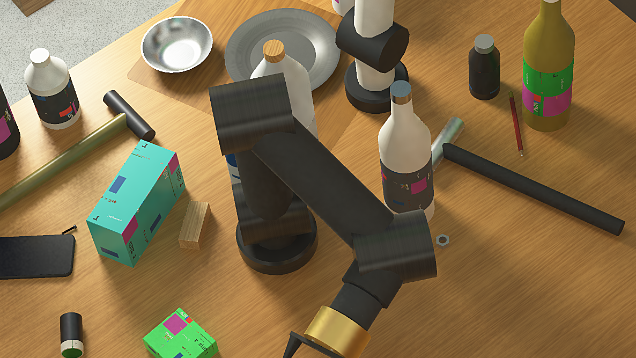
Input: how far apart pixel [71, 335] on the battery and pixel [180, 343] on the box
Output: 0.16 m
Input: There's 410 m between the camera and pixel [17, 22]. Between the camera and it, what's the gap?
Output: I think there's been a mix-up: it looks like 4.03 m, not 410 m.
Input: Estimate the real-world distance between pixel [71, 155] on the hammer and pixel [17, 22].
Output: 1.49 m
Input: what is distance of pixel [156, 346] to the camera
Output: 2.4 m
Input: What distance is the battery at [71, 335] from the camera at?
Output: 2.42 m
